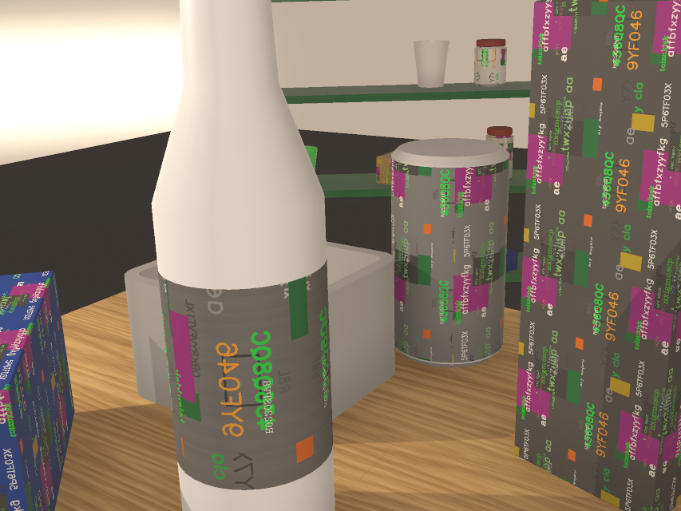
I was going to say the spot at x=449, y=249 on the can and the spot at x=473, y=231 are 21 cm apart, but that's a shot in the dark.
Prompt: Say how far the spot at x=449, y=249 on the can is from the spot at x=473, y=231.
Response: Approximately 1.6 cm.

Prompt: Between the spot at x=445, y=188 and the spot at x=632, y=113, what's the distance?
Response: roughly 14.7 cm

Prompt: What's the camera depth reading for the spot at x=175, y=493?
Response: About 35.3 cm.

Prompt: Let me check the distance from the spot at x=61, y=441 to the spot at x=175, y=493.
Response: approx 6.3 cm

